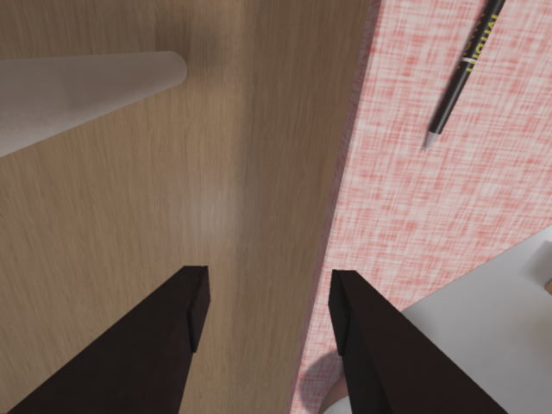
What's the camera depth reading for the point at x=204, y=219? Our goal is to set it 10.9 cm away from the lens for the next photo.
112.9 cm or so.
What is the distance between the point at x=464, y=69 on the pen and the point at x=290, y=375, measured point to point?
165.6 cm or so.
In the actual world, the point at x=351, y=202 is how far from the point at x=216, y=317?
Looks like 127.7 cm.
